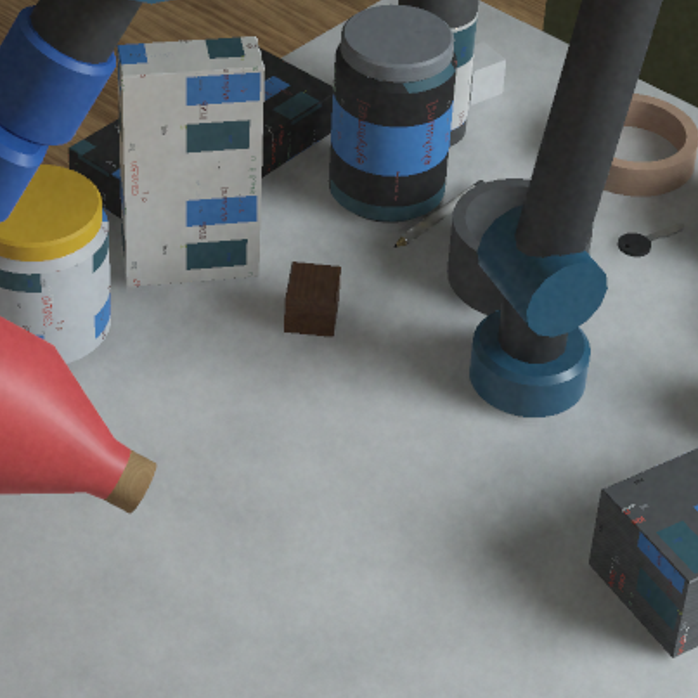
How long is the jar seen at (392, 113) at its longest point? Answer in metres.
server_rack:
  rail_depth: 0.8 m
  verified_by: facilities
0.15 m
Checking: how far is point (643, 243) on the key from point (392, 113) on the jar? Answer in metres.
0.2 m
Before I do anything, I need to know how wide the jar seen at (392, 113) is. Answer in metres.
0.08 m
